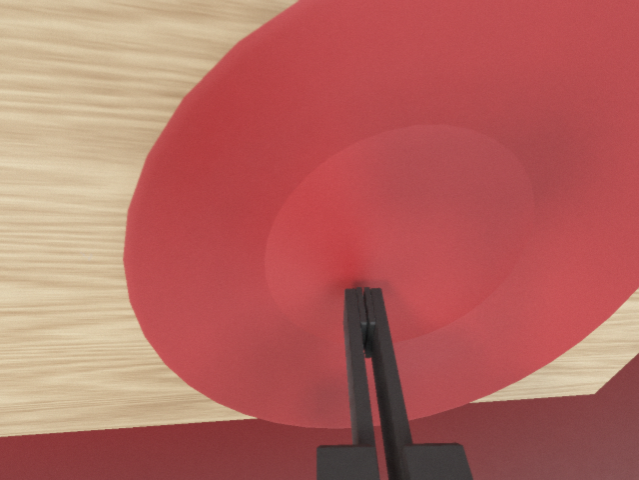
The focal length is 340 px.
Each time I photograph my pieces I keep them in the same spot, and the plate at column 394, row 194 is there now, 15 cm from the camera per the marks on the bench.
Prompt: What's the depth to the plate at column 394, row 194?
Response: 15 cm

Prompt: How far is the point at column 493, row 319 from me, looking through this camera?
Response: approx. 20.6 cm

